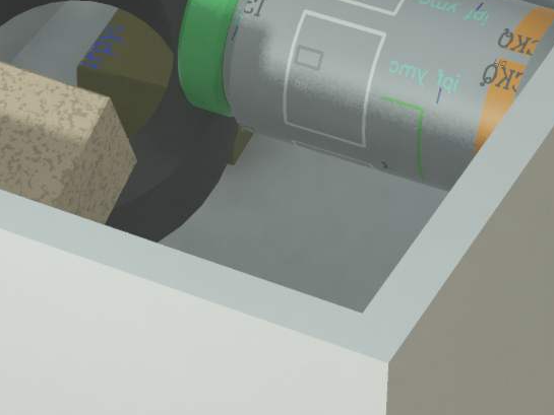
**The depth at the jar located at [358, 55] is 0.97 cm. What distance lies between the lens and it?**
About 0.974 metres, going by the photo. Is 0.97 cm a typo?

